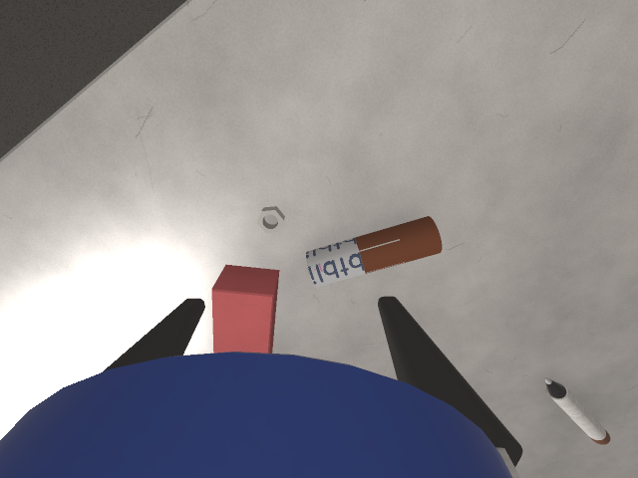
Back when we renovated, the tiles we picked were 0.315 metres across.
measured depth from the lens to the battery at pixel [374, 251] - 0.145 metres
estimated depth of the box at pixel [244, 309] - 0.15 metres
